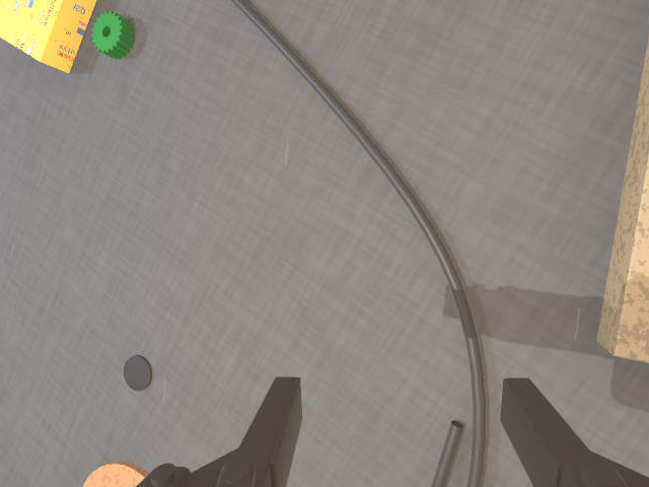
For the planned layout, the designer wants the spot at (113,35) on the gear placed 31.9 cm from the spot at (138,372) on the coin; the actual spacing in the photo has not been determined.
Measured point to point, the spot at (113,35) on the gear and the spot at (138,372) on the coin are 24.2 cm apart.
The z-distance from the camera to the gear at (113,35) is 28.7 cm.
